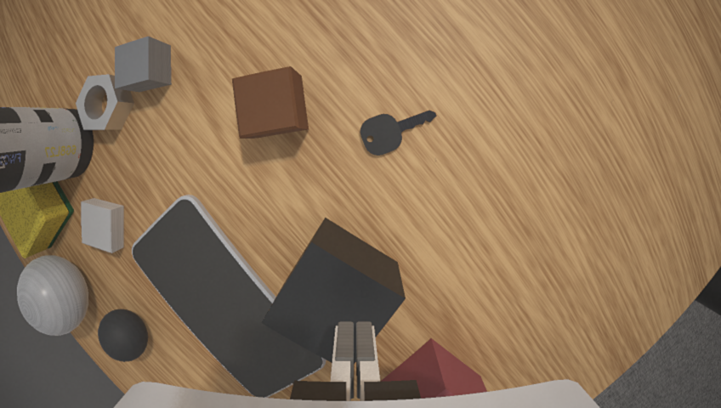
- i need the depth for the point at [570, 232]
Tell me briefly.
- Somewhere near 0.22 m.
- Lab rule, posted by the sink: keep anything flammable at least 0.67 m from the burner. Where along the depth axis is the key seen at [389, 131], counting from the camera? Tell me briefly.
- 0.21 m or so.
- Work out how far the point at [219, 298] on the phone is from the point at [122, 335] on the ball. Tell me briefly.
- About 0.09 m.
